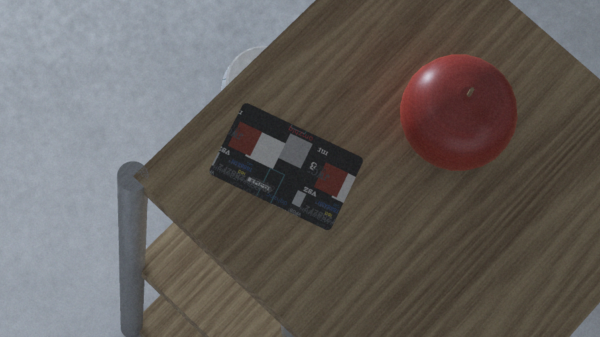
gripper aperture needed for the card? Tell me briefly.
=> The true width of the card is 2.1 inches.
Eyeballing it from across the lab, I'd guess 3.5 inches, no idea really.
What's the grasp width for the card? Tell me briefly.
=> The card measures 2.1 inches across.
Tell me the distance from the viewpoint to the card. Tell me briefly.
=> Seen from the camera, the card lies at a depth of 41.5 inches.
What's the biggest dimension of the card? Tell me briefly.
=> The true length of the card, not its pixel size, is 3.4 inches.
